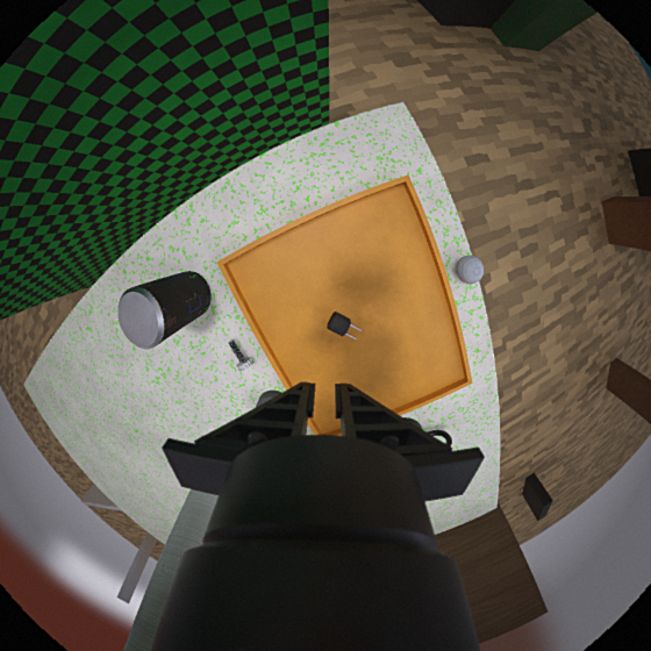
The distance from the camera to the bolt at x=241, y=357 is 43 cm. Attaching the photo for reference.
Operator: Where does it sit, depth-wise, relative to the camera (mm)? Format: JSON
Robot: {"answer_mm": 430}
